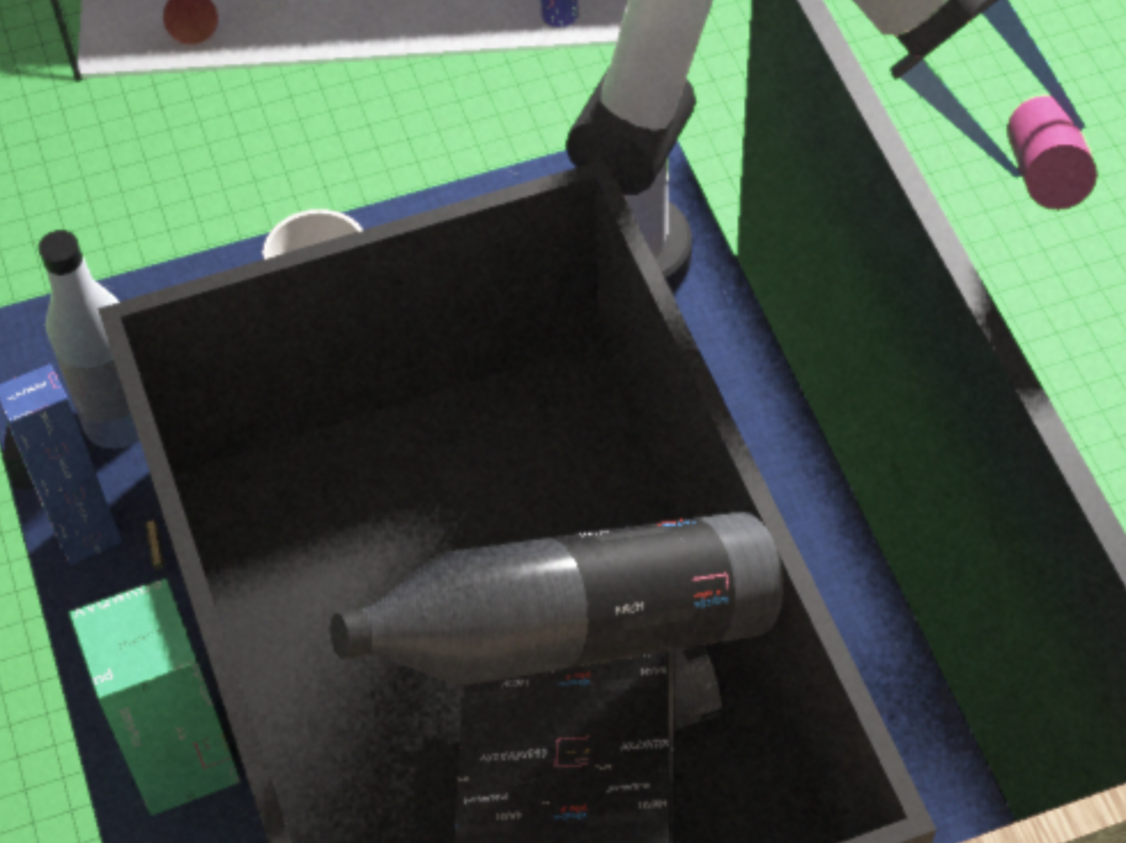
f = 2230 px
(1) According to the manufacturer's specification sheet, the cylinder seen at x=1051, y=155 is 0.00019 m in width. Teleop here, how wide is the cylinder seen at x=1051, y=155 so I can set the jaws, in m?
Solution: I think there's been a mix-up: it looks like 0.05 m, not 0.00019 m.
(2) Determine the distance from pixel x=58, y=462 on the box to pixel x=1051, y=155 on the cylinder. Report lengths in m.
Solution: About 0.77 m, straight-line.
